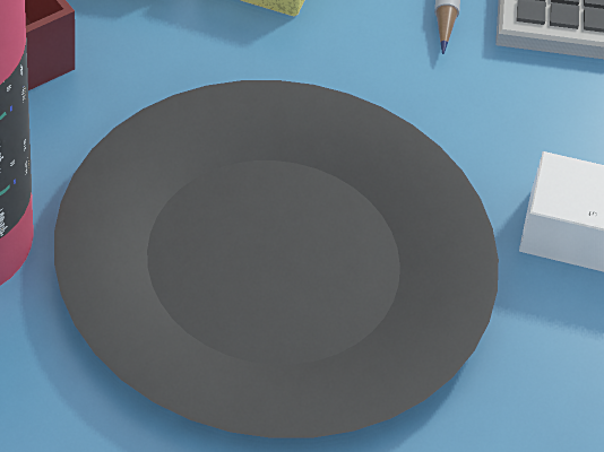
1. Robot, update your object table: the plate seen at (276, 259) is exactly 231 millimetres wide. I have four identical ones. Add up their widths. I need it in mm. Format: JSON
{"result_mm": 924}
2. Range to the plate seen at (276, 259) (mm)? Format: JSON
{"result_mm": 1004}
